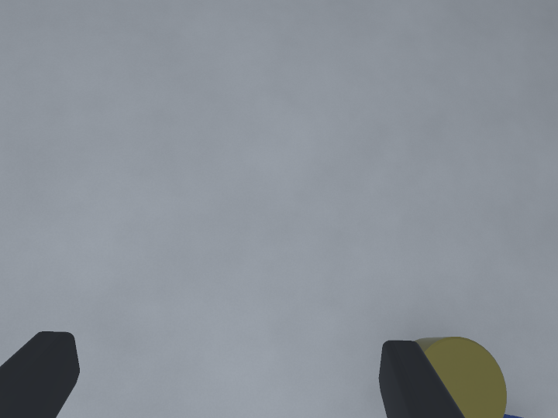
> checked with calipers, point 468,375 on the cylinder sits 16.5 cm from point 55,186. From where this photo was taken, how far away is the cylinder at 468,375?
Approximately 15.4 cm.
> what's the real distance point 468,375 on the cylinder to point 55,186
16.5 cm.
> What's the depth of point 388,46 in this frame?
Approximately 21.6 cm.
